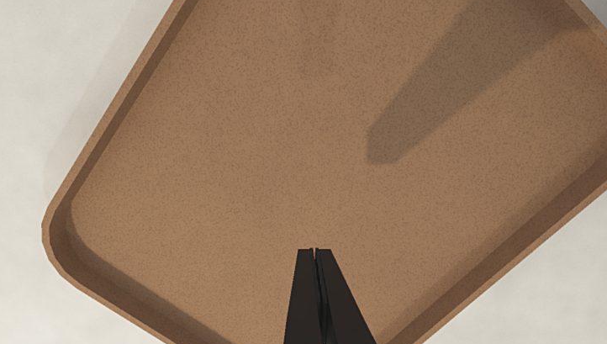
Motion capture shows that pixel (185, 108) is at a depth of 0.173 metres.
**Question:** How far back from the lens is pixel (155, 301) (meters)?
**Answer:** about 0.206 metres

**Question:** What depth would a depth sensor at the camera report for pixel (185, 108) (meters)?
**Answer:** 0.173 metres

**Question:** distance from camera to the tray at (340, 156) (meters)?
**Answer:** about 0.183 metres

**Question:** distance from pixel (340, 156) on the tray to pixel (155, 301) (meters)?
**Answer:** about 0.156 metres

